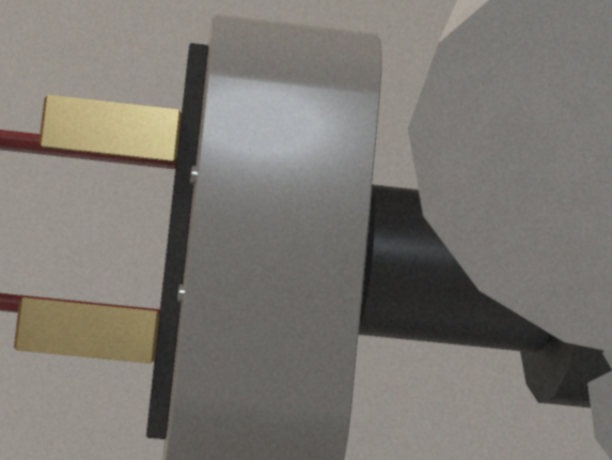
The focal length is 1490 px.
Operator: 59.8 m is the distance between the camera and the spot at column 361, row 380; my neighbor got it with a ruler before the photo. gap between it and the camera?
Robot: 59.8 m can't be right. It looks like about 59.8 cm.
